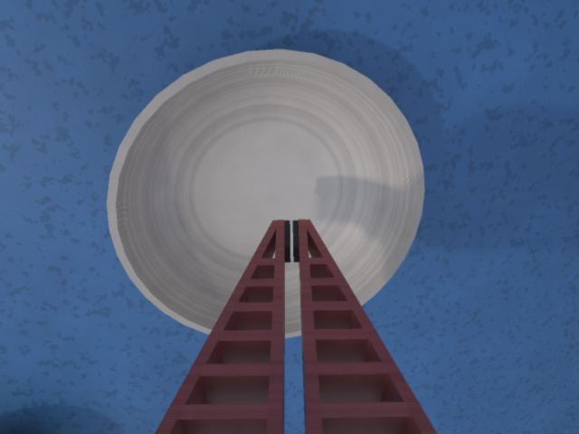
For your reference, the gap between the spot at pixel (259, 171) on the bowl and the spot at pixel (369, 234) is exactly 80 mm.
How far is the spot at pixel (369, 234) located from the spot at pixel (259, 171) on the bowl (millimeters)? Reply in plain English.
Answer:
It's 80 mm.
